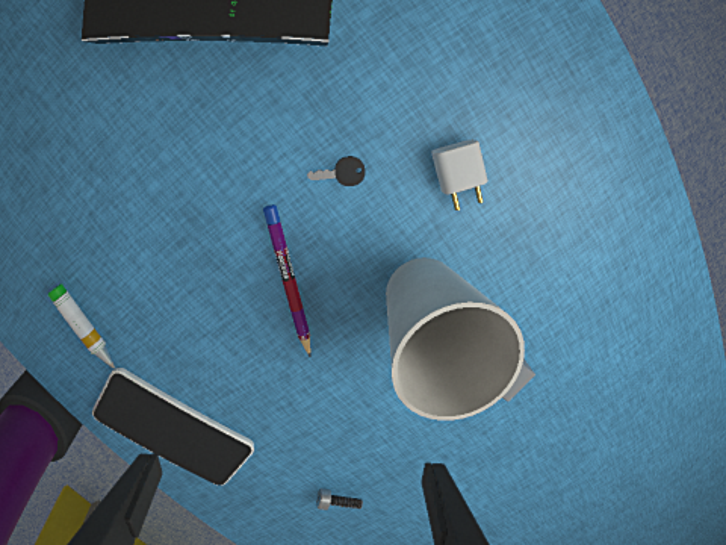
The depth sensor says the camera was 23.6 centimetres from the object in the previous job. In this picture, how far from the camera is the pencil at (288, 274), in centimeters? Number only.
34.9
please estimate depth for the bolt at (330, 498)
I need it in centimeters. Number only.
43
